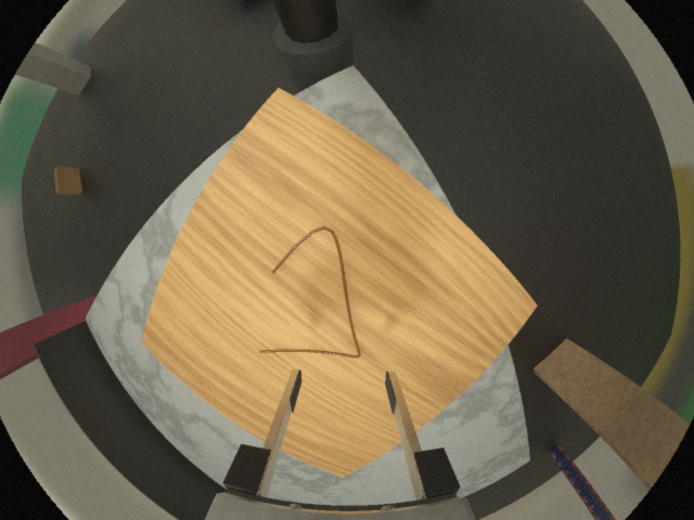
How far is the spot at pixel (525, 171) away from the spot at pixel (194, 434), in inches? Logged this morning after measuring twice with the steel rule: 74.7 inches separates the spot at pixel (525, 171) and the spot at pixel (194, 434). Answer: 74.7 inches
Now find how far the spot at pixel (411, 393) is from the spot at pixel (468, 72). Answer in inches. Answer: 68.1 inches
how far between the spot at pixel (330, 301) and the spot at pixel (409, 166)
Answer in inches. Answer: 7.1 inches
